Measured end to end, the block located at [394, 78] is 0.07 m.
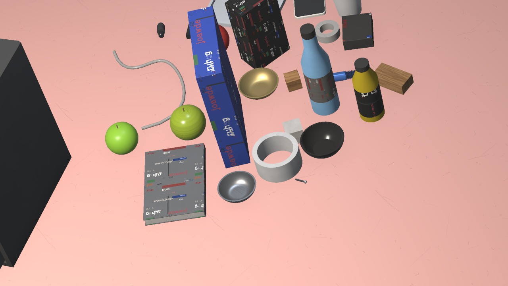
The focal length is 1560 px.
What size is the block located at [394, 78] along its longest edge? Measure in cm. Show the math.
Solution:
Real span: about 7.0 cm (as stated)
There's nothing to calculate: the length is 7.0 cm.
